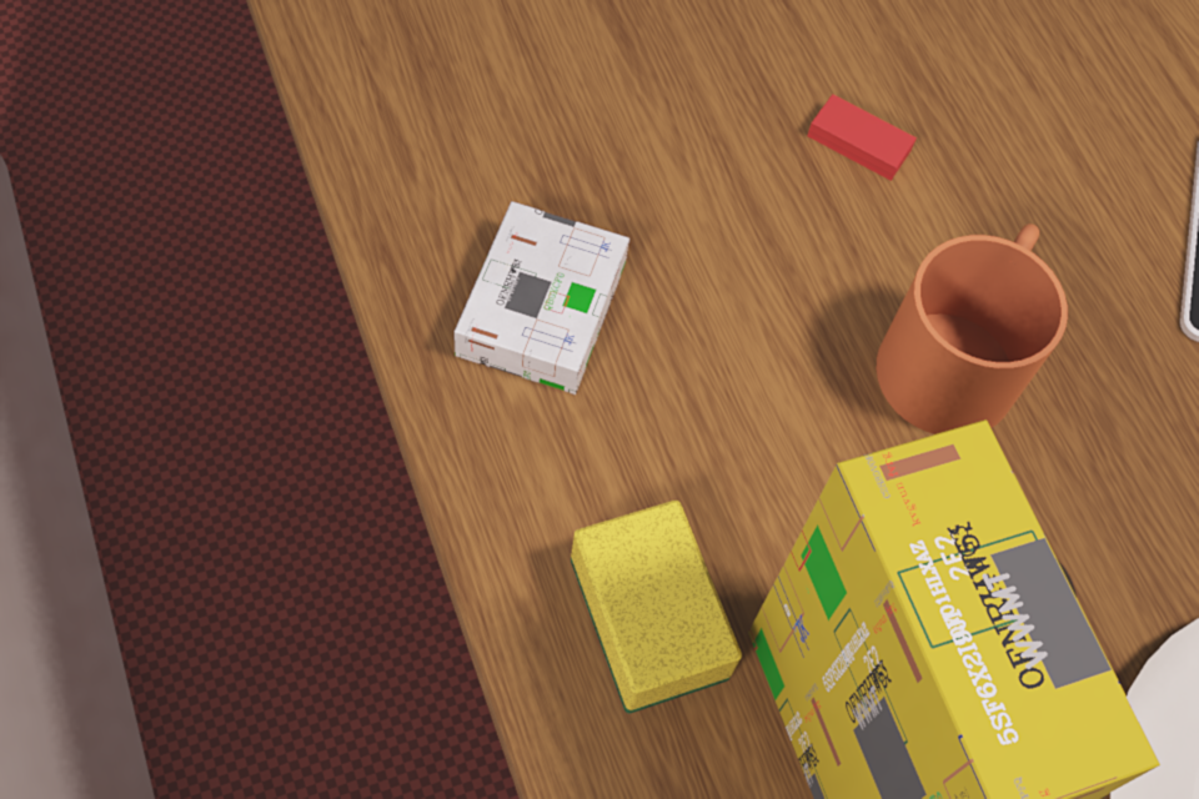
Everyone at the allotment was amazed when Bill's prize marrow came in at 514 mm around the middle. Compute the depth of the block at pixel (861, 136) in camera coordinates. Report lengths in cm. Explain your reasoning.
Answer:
Actual span ≈ 2.9 cm
Opposite edges: (850, 157), (872, 115)
Span in the image = √((872 - 850)² + (157 - 115)²) = 47 px
Focal length ≈ 1430 px
Distance from the camera = focal length × actual span / span in the image = 1430 × 2.9 / 47 = 88.2 cm
